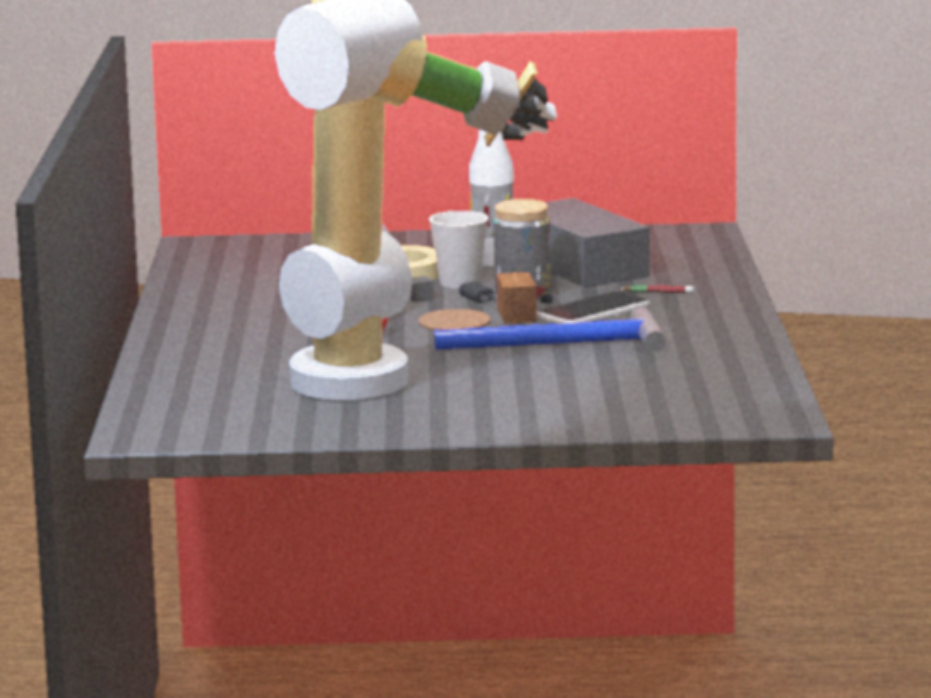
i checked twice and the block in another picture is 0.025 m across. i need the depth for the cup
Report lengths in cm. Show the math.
Physical size ≈ 6.5 cm
Edges: (434, 249), (482, 249)
Size in pixels = 482 - 434 = 48 px
Focal length ≈ 2820 px
Depth = focal length * physical size / size in pixels = 2820 * 6.5 / 48 = 381.9 cm
